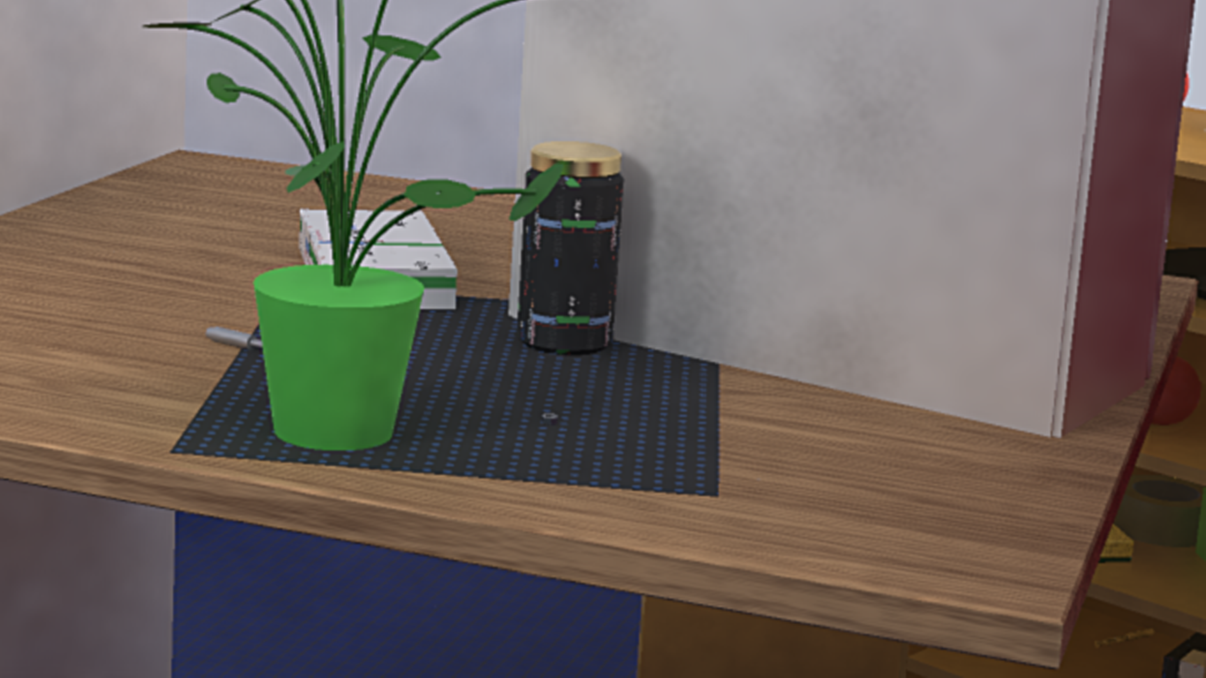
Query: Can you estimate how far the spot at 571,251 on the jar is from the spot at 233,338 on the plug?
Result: It's about 0.26 m.
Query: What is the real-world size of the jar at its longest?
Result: I'd put the jar at 0.16 m.
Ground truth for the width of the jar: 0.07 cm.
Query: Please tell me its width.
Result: 0.07 cm can't be right. It looks like about 0.07 m.
